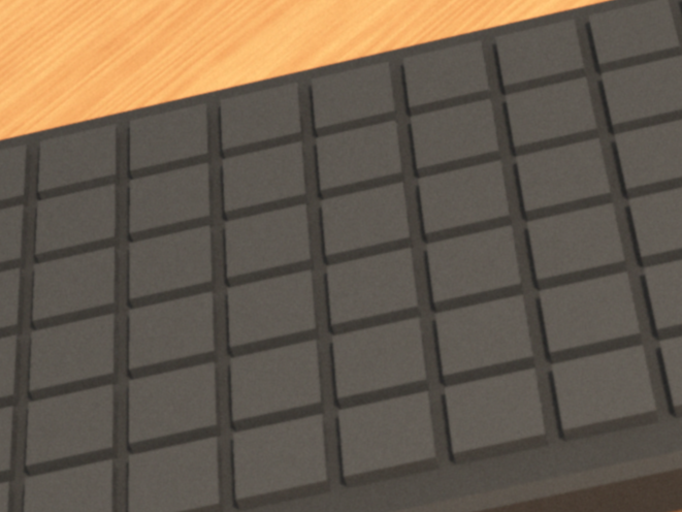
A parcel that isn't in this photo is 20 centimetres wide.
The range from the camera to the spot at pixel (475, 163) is 50 centimetres.
